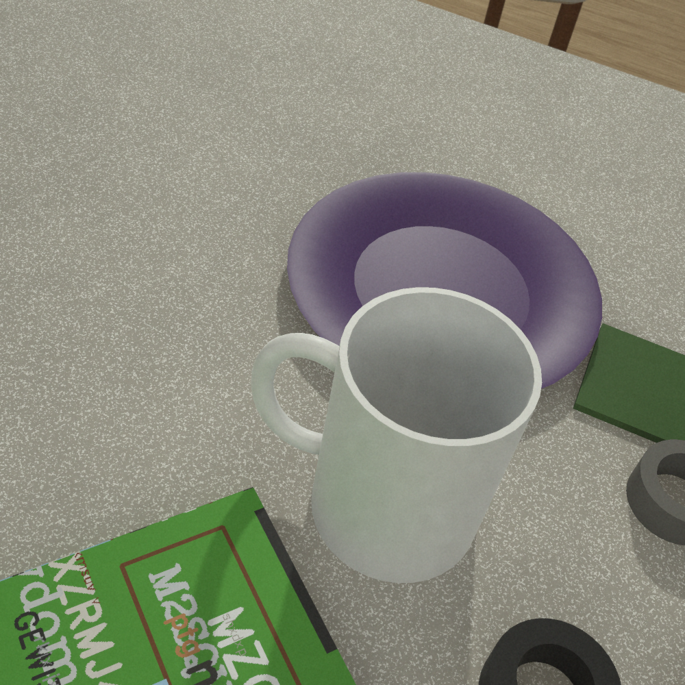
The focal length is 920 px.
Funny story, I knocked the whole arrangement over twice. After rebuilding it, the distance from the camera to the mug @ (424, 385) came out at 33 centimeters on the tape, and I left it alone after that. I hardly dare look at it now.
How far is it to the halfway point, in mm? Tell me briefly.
That comes to 165mm.
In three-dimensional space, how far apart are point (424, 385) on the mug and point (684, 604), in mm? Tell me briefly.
120mm
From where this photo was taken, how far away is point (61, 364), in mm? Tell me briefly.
It's 361mm away.
